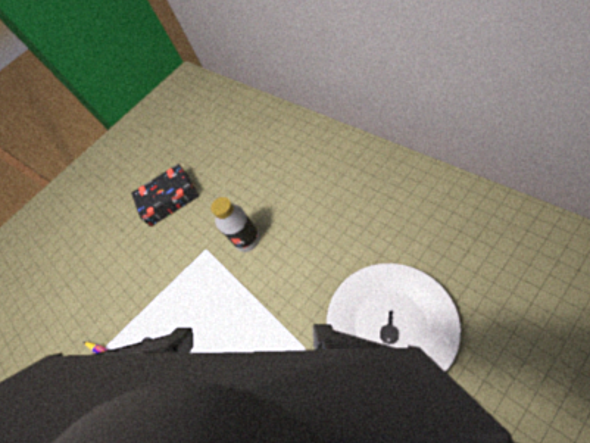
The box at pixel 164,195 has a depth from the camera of 61.8 centimeters.
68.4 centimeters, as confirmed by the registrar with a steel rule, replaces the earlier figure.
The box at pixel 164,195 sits 68.4 centimeters from the camera.
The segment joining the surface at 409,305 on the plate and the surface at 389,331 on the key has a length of 5.1 centimeters.
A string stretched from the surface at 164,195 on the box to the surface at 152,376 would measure 63.7 centimeters.
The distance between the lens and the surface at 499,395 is 41.3 centimeters.
